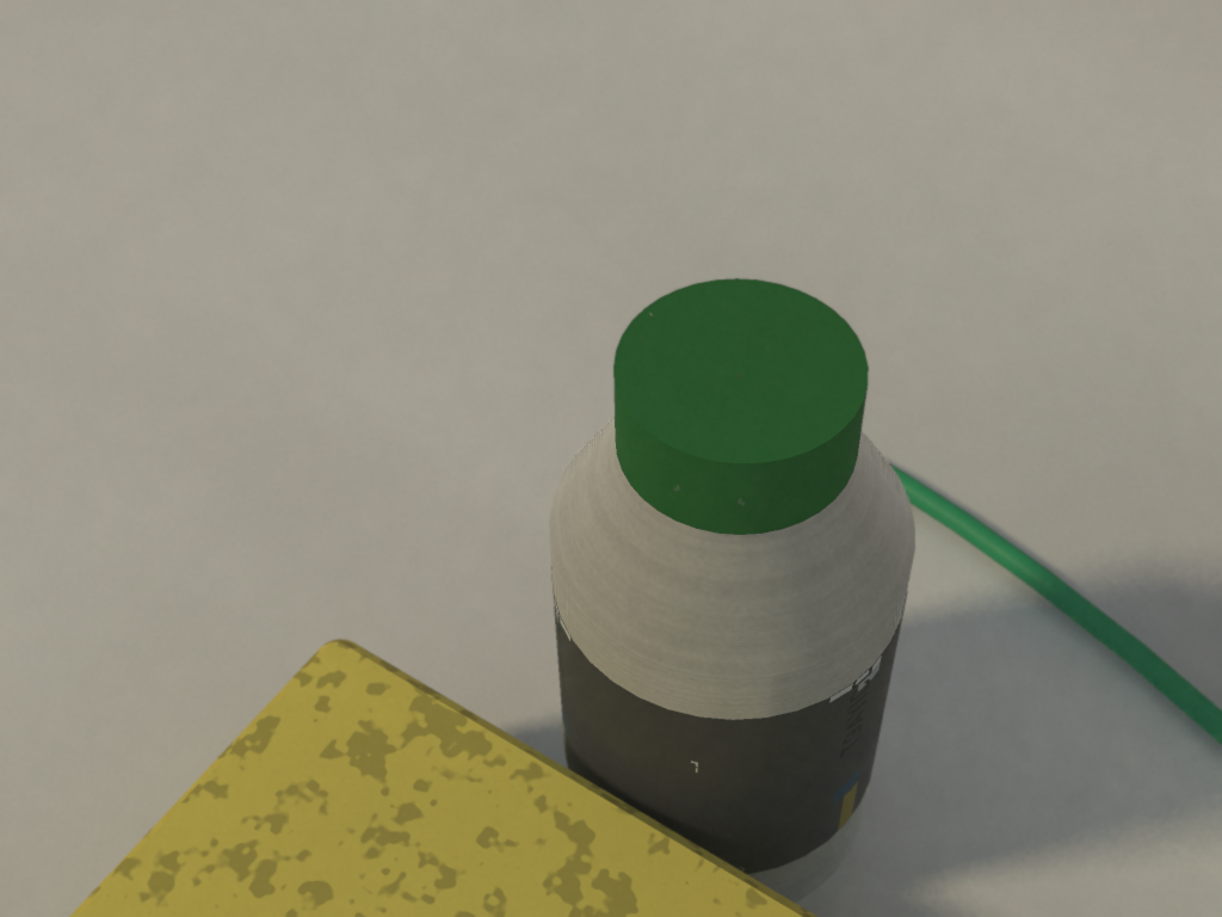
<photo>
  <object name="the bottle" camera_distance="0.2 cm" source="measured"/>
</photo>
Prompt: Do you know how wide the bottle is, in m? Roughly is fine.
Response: ~0.05m

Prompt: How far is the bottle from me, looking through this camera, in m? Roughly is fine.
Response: 0.2 cm can't be right. It looks like about 0.2m.

